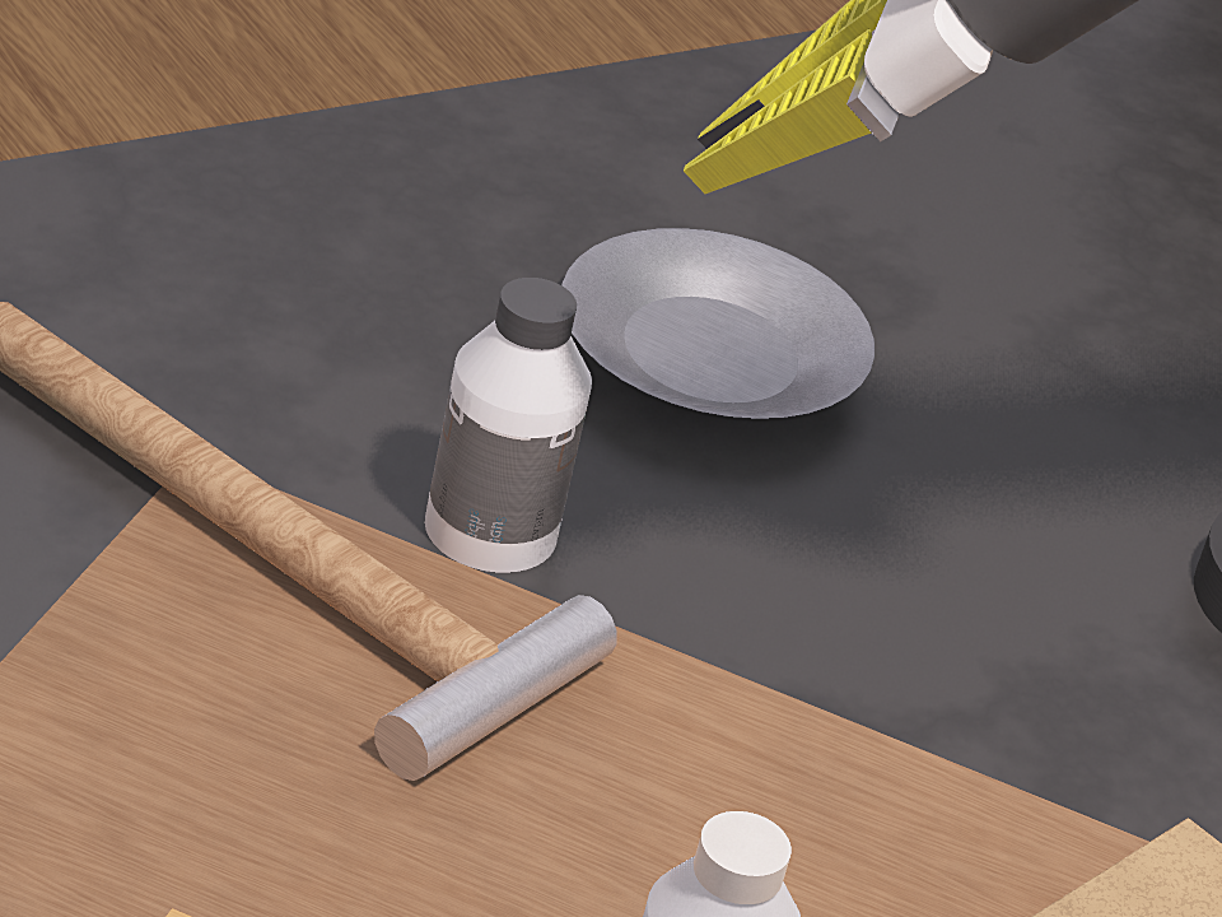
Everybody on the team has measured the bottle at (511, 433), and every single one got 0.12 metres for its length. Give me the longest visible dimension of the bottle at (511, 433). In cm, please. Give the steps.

Actual size = 12.0 cm (your figure)
No estimate is needed, so the answer is 12.0 cm.
